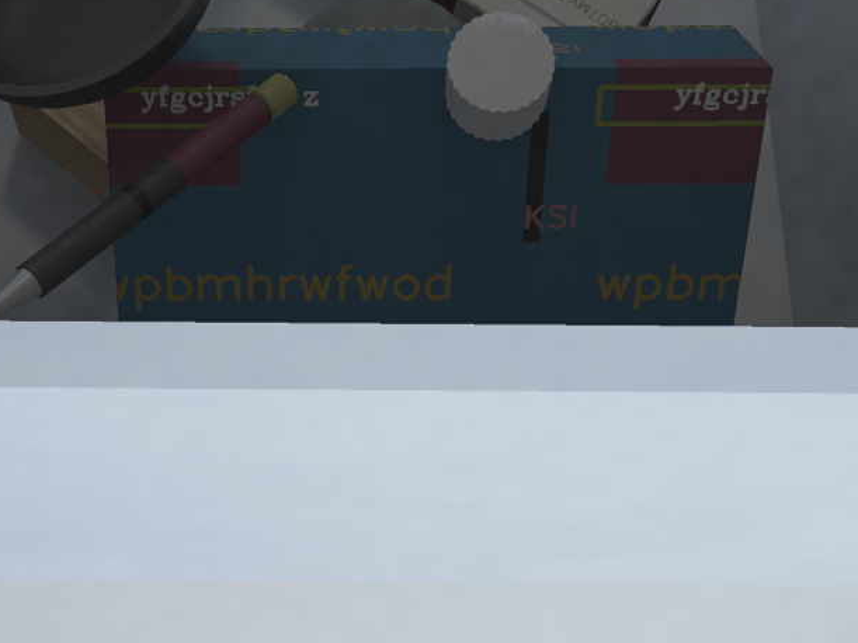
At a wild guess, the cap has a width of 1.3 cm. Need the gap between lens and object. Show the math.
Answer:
Physical size ≈ 2.5 cm
Edge pixels: (447, 62), (547, 89)
Apparent size = √((547 − 447)² + (89 − 62)²) = 104 px
Focal length ≈ 1450 px
Distance = focal length × physical size ÷ apparent size = 1450 × 2.5 ÷ 104 = 34.9 cm
